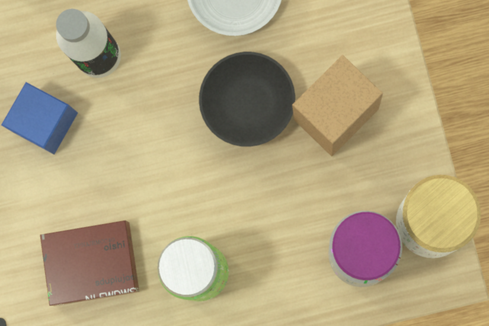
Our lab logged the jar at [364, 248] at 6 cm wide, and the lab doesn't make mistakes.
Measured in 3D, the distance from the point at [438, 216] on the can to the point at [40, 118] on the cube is 37 cm.
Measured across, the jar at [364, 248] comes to 6 cm.
